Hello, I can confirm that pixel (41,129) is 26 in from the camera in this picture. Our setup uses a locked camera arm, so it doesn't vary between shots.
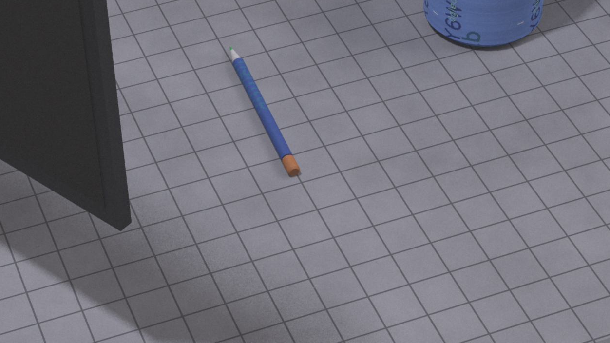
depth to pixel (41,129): 26 in
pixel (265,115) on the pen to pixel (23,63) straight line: 7 in
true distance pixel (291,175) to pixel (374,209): 2 in
